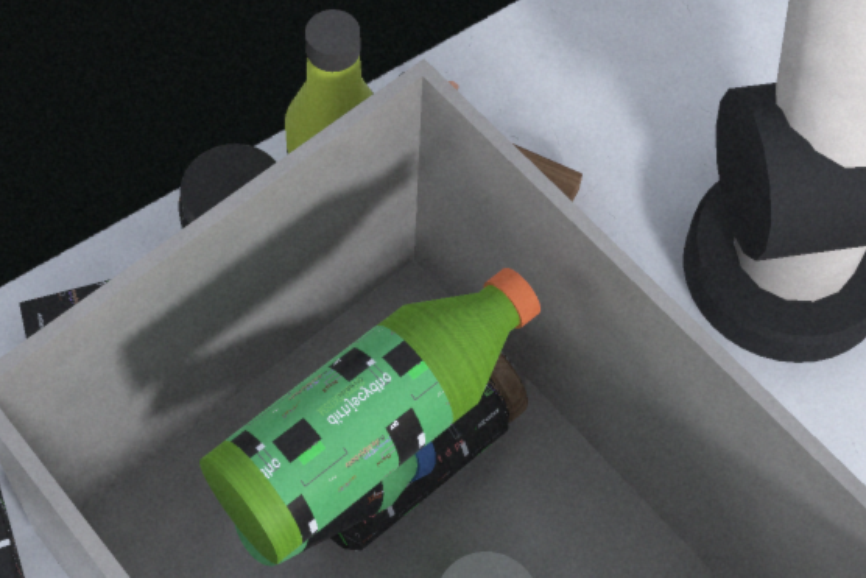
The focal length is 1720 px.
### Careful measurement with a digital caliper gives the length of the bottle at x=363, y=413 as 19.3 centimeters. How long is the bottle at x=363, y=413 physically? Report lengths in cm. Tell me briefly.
Using the given value, 19.3 centimeters.

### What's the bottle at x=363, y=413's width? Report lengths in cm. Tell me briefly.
6.2 centimeters

